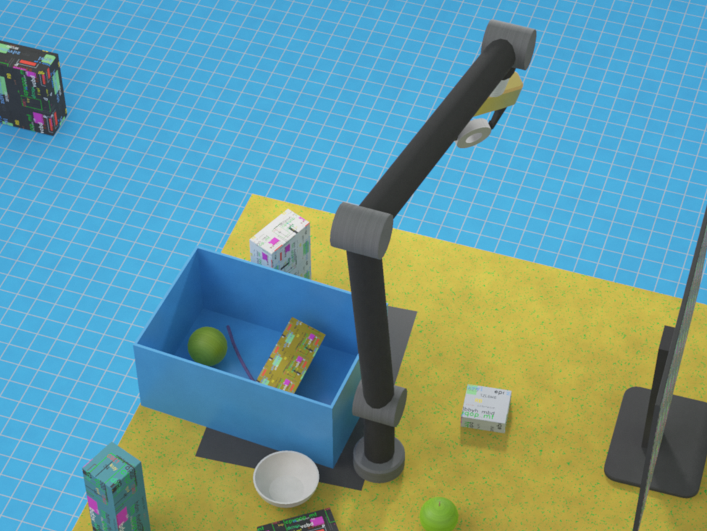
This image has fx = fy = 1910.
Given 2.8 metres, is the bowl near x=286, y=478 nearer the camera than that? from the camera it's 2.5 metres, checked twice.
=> yes
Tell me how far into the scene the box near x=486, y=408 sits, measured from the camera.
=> 2.56 metres
